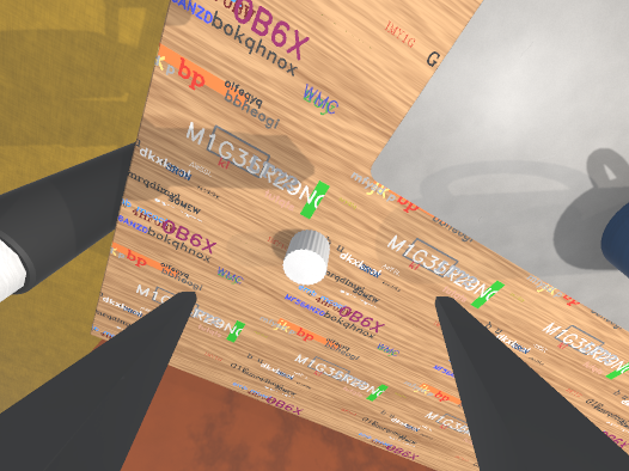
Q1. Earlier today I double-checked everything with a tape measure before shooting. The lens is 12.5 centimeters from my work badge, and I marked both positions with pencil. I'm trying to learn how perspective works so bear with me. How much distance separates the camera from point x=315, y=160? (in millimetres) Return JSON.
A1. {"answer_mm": 237}

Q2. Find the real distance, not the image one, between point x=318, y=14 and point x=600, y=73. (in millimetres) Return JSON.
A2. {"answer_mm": 183}

